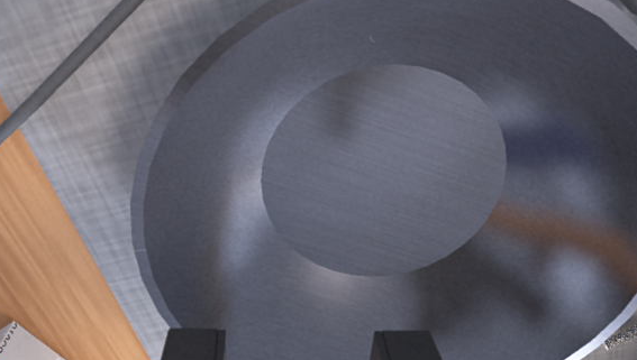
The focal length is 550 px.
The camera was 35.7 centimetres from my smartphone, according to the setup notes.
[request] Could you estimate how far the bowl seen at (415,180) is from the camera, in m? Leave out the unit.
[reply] 0.16
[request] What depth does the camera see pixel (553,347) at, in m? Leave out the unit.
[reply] 0.158
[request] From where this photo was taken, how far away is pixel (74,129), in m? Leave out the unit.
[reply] 0.15
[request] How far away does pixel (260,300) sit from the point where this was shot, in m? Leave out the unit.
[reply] 0.164
